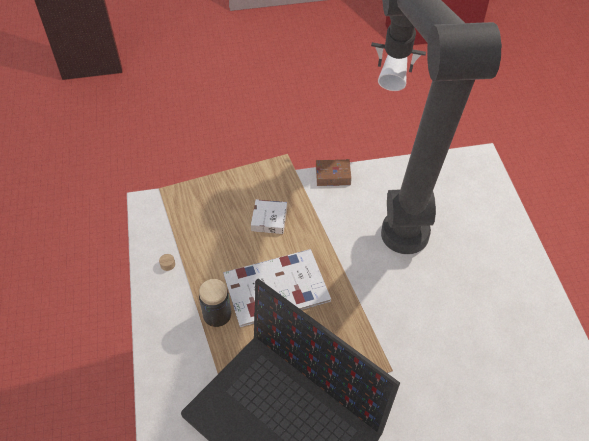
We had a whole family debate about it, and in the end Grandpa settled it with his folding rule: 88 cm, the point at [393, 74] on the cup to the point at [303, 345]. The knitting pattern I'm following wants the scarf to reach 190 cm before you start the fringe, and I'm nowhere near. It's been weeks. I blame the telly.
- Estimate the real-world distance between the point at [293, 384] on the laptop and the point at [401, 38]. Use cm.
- 100 cm.
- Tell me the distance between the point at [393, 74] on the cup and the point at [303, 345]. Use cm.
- 88 cm.
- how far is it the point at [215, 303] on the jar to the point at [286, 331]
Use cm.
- 22 cm.
